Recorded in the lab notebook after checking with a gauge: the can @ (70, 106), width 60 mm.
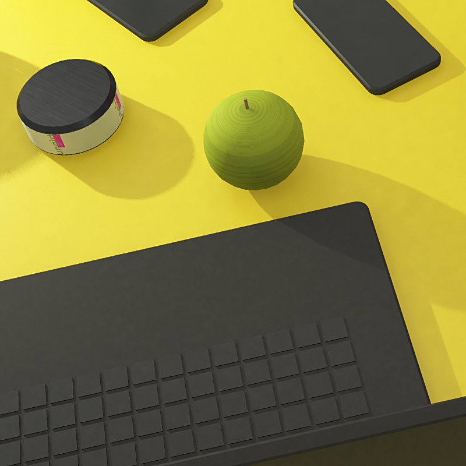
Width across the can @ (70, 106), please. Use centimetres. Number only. 6
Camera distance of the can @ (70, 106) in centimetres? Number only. 55.3
